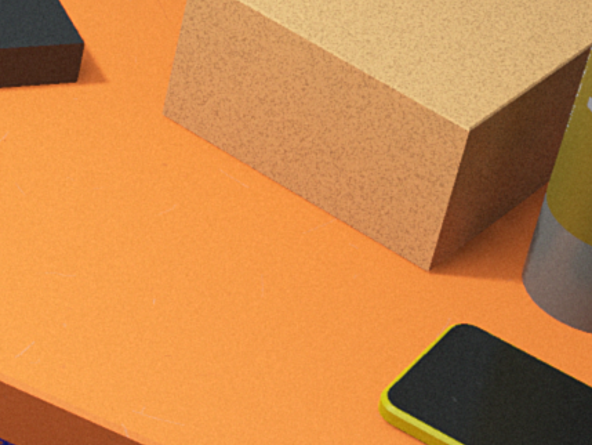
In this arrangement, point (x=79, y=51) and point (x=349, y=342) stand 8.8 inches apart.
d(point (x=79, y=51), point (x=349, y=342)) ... 8.8 inches.
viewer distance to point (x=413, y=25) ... 58.5 inches.
